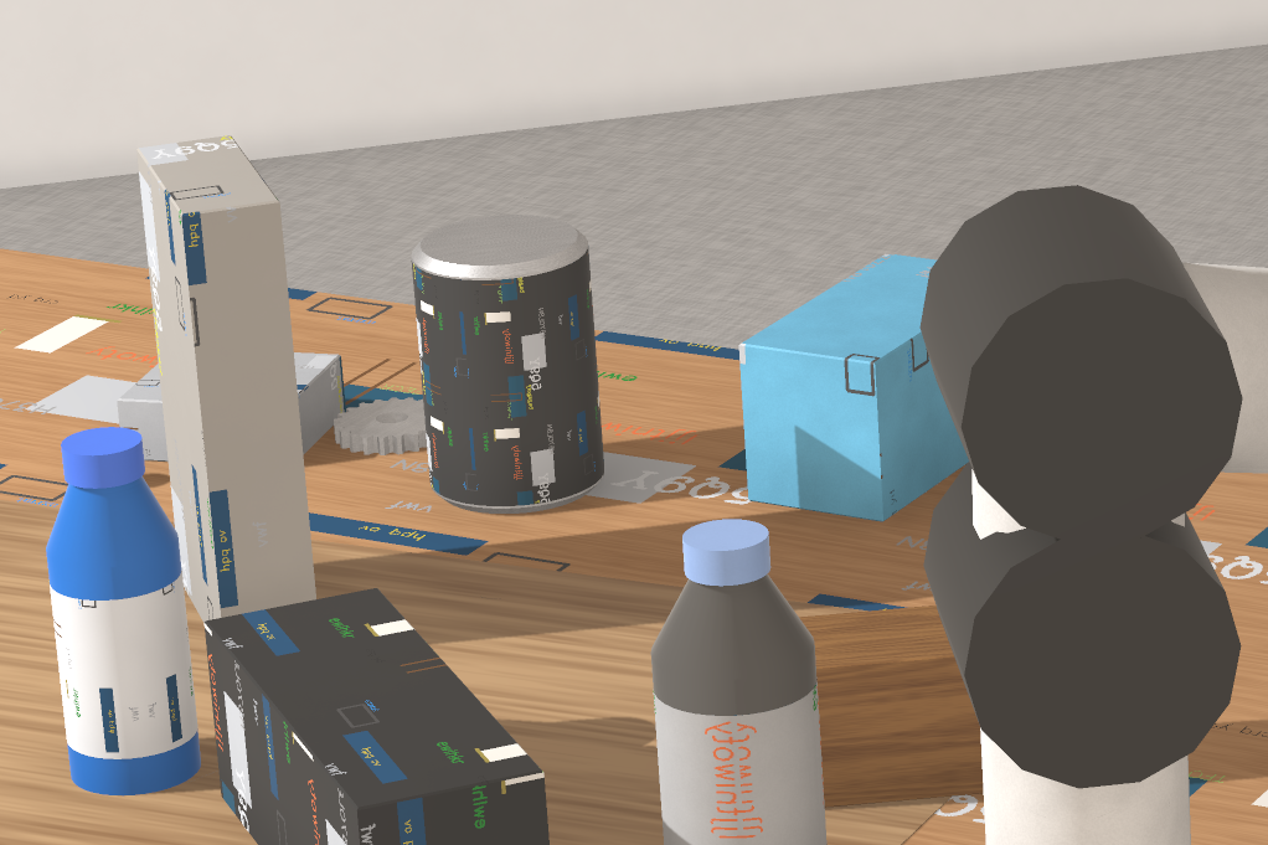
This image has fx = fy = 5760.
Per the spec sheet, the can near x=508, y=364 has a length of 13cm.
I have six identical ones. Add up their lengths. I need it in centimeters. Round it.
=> 78
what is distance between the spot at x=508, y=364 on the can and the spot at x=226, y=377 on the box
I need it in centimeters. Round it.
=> 19
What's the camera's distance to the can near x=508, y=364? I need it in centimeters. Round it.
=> 247
